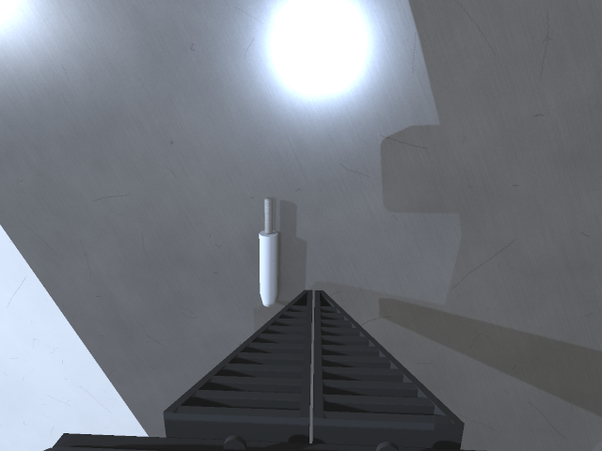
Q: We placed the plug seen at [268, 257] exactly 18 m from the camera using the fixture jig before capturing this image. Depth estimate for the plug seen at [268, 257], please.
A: Roughly 17.8 cm. The 18 m figure must have the wrong number or unit.
